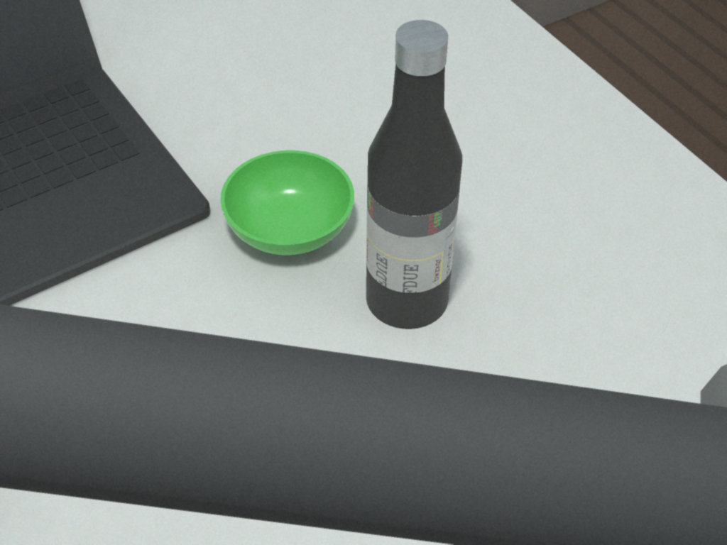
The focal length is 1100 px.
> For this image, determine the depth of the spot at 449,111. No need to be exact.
94 centimetres
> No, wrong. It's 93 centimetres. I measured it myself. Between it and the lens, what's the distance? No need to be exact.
93 centimetres
